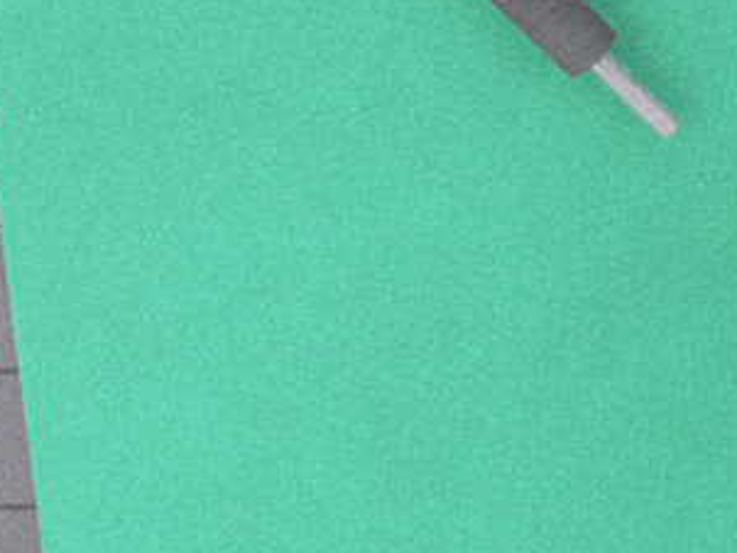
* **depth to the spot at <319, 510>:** 20.3 centimetres.
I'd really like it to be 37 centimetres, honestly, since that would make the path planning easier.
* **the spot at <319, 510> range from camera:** 20.3 centimetres.
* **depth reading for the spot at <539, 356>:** 20 centimetres.
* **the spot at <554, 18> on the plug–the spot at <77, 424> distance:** 10.3 centimetres.
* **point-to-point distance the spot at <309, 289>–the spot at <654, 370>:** 6.1 centimetres.
